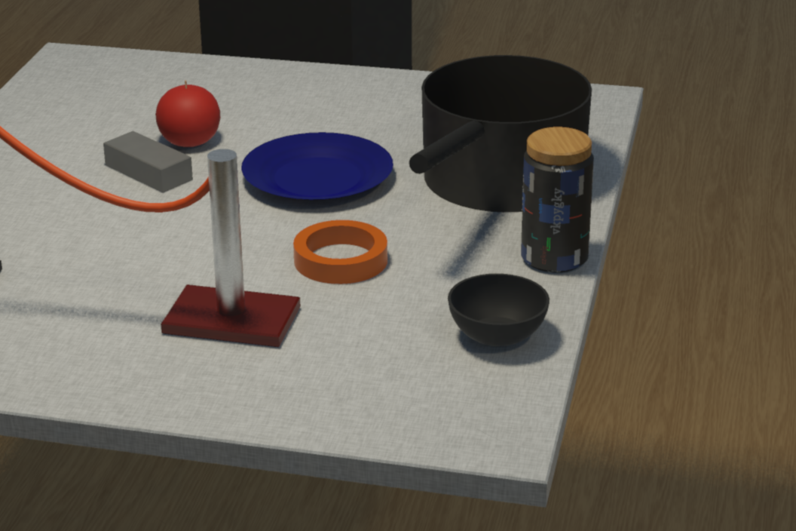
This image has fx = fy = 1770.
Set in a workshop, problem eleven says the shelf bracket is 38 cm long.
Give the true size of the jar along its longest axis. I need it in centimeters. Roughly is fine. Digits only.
16

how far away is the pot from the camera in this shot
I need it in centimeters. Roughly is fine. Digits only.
201

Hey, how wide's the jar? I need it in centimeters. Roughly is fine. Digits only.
7

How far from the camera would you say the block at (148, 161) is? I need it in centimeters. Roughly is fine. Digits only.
212

